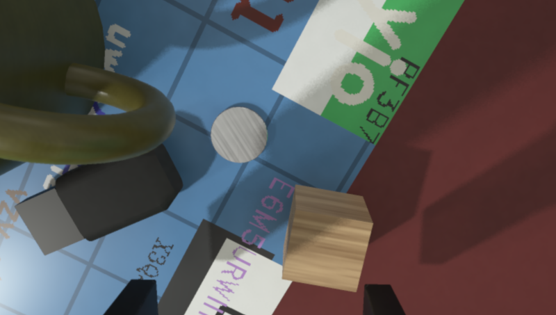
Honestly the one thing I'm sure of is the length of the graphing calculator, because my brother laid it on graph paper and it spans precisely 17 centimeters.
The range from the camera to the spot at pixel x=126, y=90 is 13.8 centimeters.
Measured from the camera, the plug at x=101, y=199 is 16.2 centimeters away.
